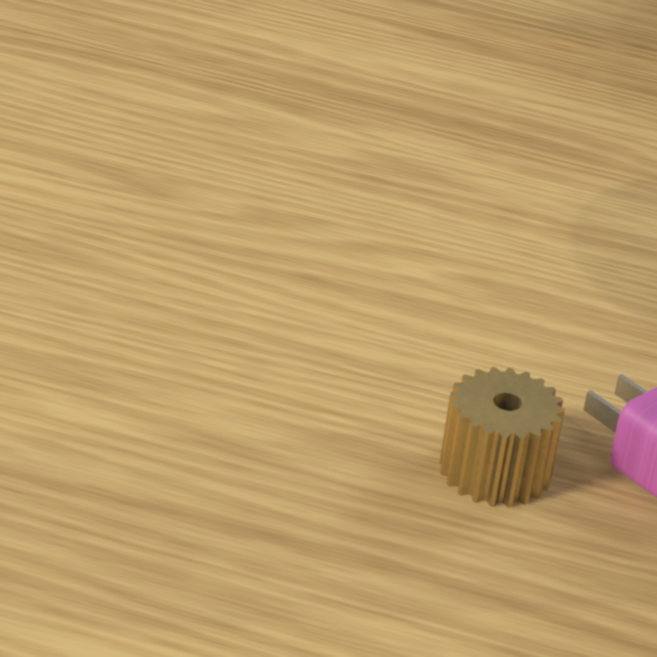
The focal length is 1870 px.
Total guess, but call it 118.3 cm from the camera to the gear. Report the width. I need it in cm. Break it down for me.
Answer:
Depth ≈ 47.7 cm
Edge pixels: (445, 426), (557, 448)
Apparent size = √((557 − 445)² + (448 − 426)²) = 114 px
Physical size = depth × apparent size ÷ focal length = 47.7 × 114 ÷ 1870 = 2.9 cm
